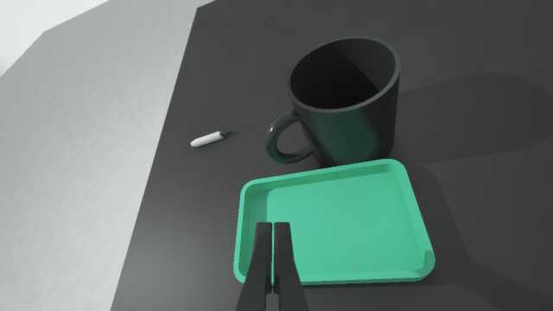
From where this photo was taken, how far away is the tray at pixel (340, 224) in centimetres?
approx. 19.9 cm
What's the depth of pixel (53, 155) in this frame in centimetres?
approx. 186.5 cm
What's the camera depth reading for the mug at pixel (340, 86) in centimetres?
approx. 23.9 cm
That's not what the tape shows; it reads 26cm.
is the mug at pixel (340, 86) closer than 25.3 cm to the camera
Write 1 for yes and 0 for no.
0
